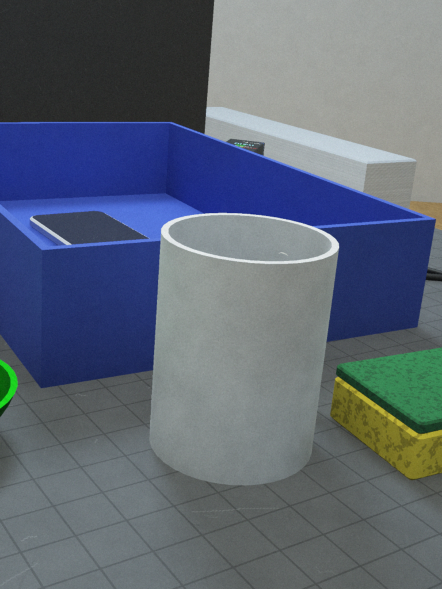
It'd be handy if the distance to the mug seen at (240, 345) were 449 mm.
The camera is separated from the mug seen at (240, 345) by 335 mm.
